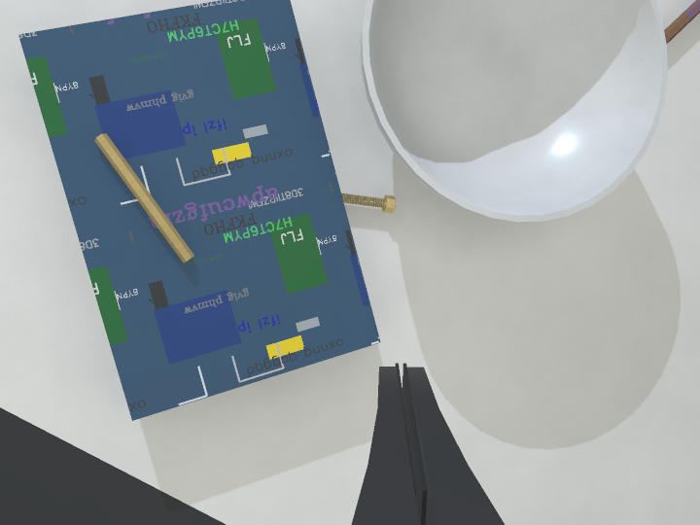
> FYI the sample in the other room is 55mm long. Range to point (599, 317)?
331mm
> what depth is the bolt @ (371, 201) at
295mm
